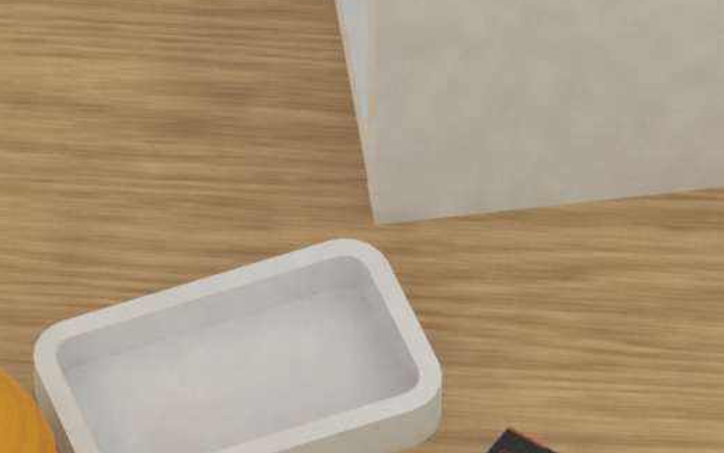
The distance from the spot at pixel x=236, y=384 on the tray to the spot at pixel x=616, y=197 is 15 centimeters.
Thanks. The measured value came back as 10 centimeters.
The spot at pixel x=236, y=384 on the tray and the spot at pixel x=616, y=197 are 10 centimeters apart.
